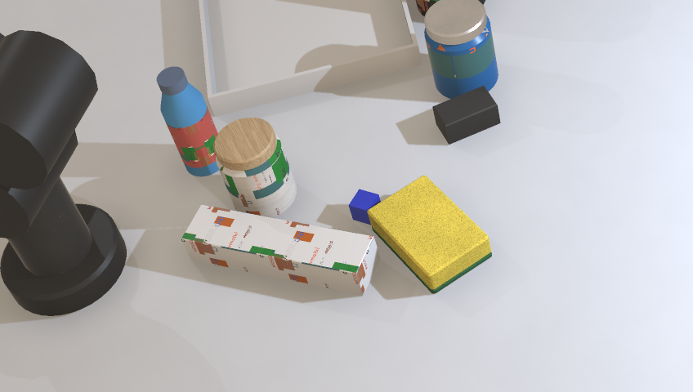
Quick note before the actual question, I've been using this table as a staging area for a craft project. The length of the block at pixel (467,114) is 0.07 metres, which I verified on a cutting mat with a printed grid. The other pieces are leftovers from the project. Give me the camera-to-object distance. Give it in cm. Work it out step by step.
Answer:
Actual size ≈ 7.0 cm (from the question)
Edges: (438, 126), (495, 102)
Size in the image = √((495 − 438)² + (126 − 102)²) = 62 px
Focal length ≈ 1280 px
Depth = focal length × actual size ÷ size in the image = 1280 × 7.0 ÷ 62 = 144.5 cm
